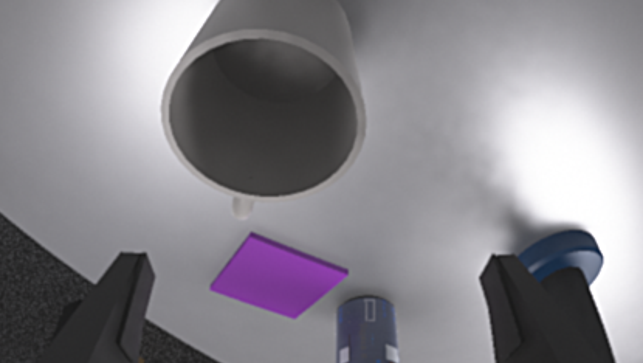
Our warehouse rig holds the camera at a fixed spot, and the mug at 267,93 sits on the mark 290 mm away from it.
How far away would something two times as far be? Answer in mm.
580 millimetres.
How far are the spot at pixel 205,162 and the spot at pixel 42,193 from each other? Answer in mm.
Roughly 271 millimetres.
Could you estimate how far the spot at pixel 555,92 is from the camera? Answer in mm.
Roughly 291 millimetres.
